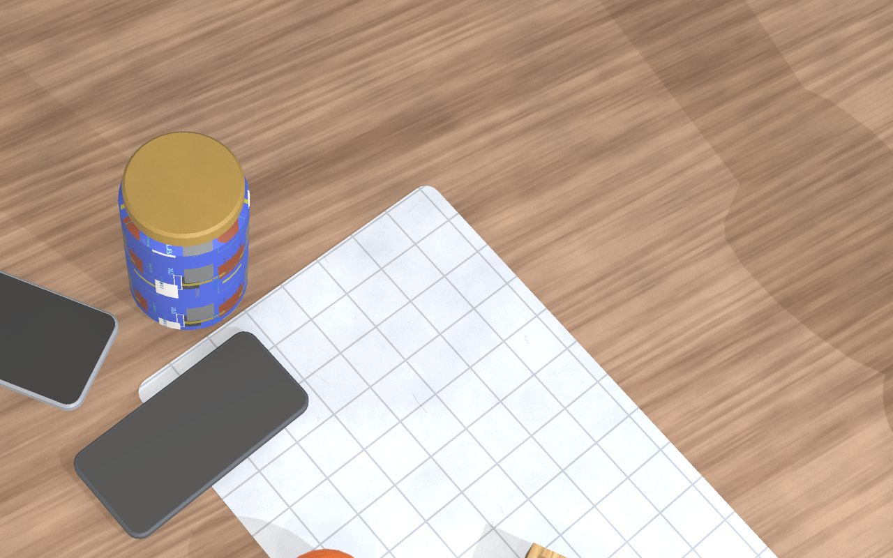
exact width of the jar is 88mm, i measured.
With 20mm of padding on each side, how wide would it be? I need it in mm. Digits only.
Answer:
128
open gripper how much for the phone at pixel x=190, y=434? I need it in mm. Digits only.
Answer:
82
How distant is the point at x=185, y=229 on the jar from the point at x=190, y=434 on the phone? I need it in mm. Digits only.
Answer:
177
